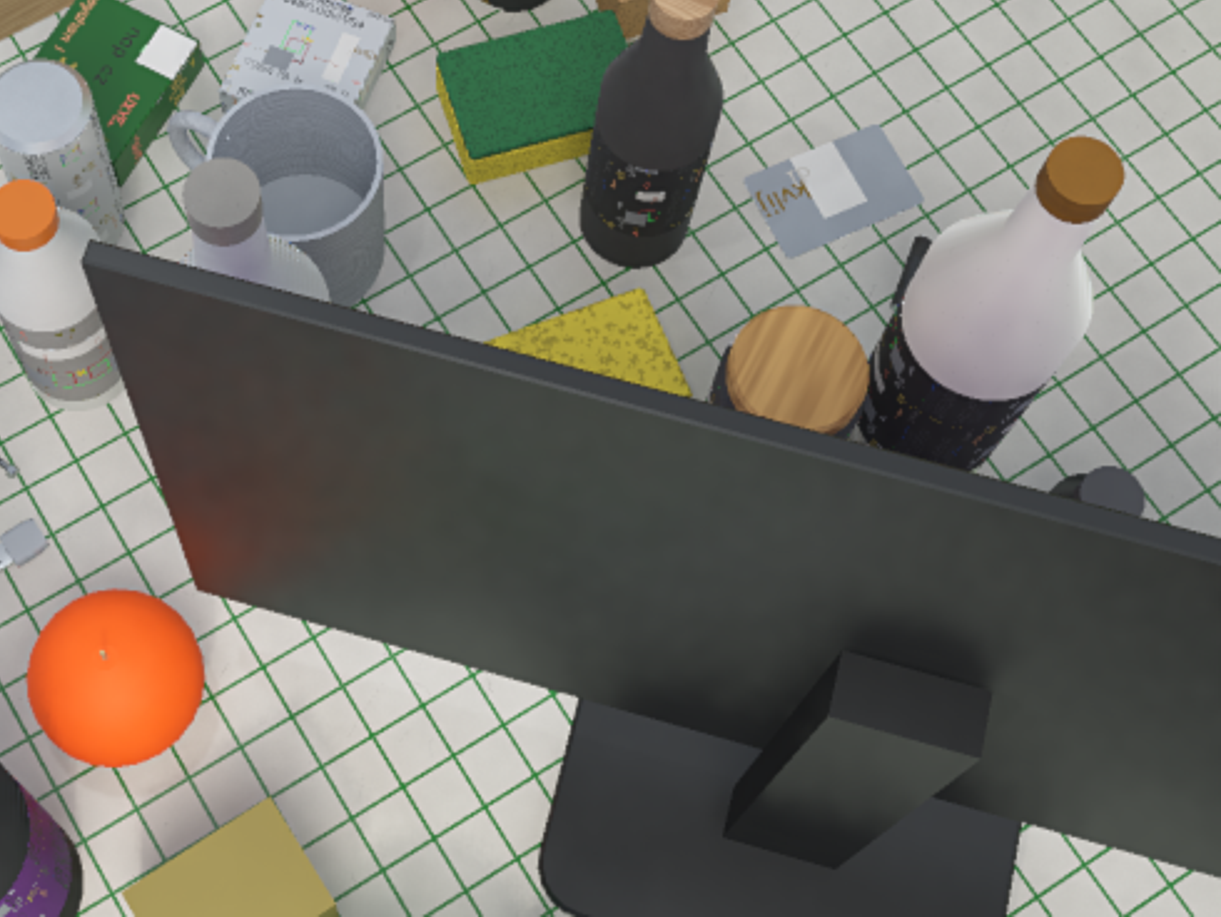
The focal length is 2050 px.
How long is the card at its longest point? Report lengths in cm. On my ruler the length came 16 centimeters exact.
16 centimeters
